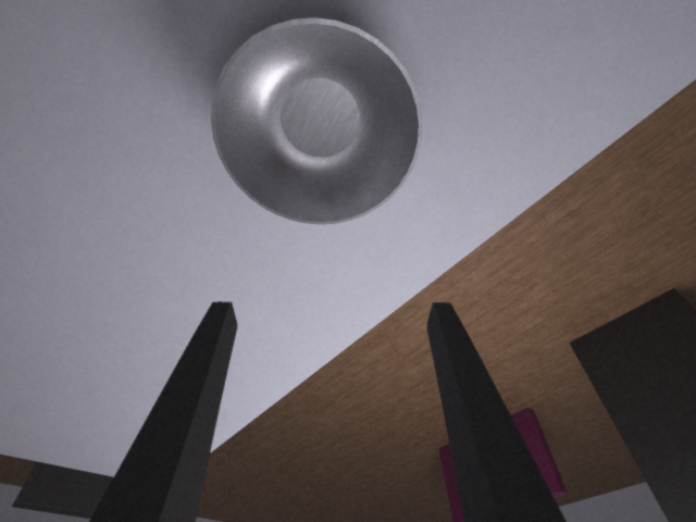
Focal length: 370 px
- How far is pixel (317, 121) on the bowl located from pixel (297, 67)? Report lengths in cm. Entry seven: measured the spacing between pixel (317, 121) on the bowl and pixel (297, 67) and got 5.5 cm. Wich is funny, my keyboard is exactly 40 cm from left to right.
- 5.5 cm
